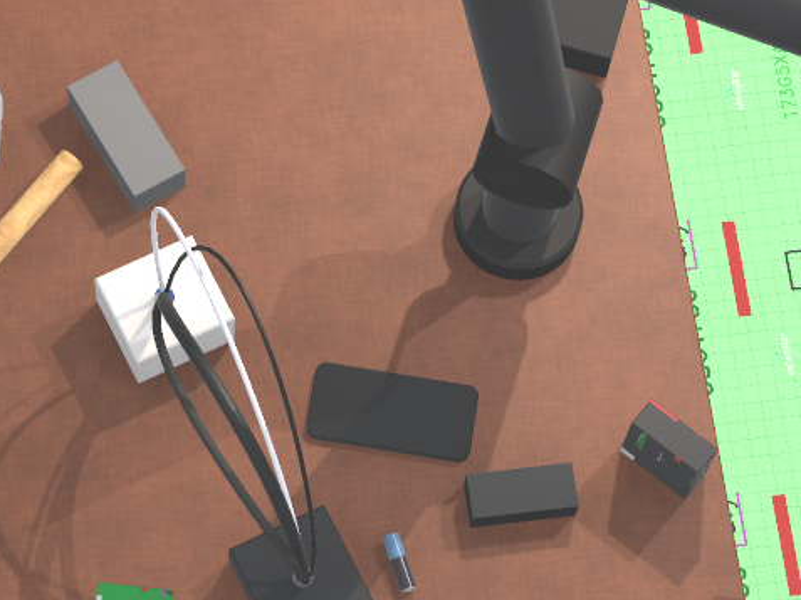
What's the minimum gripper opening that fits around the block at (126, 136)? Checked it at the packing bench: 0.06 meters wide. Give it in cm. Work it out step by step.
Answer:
Actual span: about 6.0 cm (given)
So the width is 6.0 cm.
